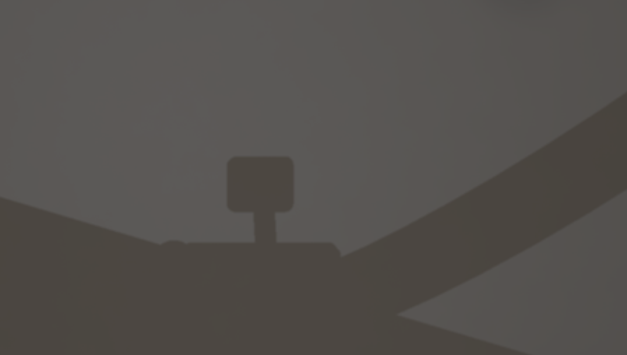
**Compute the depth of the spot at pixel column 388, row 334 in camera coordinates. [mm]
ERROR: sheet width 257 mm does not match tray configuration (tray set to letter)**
938 mm

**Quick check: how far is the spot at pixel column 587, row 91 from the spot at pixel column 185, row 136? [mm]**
513 mm

